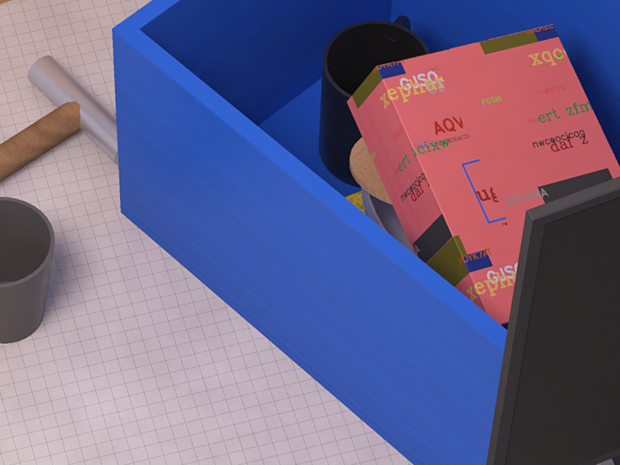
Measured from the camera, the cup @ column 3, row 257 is 2m away.
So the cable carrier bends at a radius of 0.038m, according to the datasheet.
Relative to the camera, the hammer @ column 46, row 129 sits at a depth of 2.1m.
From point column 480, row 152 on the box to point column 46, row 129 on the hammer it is 0.4m.
